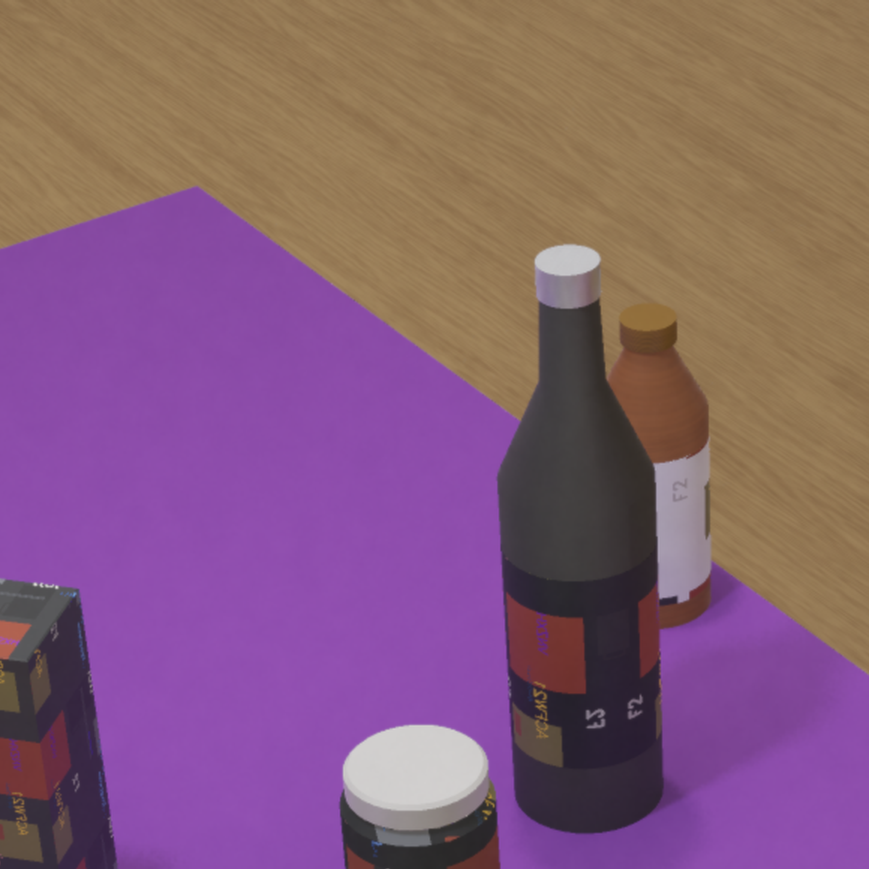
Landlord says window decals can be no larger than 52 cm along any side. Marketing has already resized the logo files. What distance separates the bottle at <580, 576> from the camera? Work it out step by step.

True size ~ 7.5 cm
Opposite edges: (500, 542), (656, 537)
Size in the image = sqrt((656 - 500)**2 + (542 - 537)**2) = 156 px
Focal length ~ 3530 px
Distance = focal length * true size / size in the image = 3530 * 7.5 / 156 = 169.7 cm
